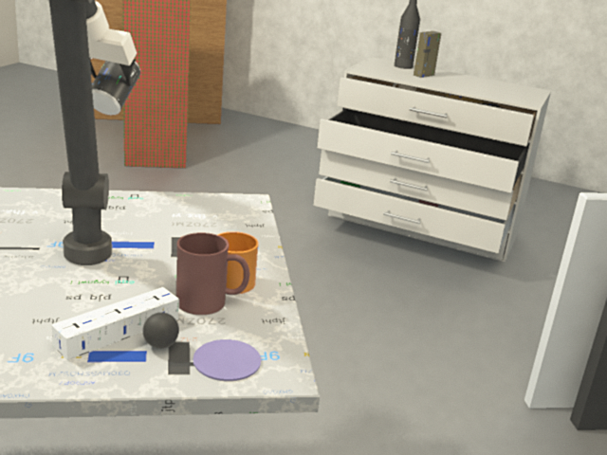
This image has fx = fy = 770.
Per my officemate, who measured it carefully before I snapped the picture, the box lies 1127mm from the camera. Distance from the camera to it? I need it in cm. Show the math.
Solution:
Depth = 112.7 cm (given)
There's nothing to calculate: the depth is 112.7 cm.
